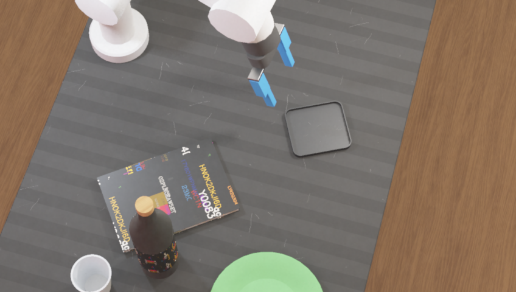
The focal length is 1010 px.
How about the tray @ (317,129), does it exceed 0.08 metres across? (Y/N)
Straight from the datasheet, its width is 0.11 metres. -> Y.
